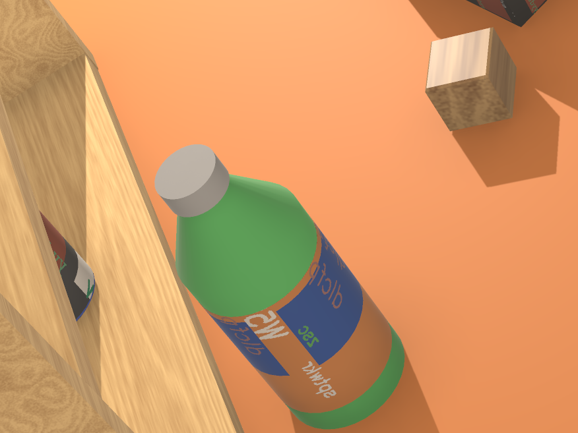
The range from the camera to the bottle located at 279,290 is 35 inches.
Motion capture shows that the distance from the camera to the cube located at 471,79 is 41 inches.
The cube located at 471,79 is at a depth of 41 inches.
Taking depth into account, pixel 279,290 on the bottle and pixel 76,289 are 8 inches apart.
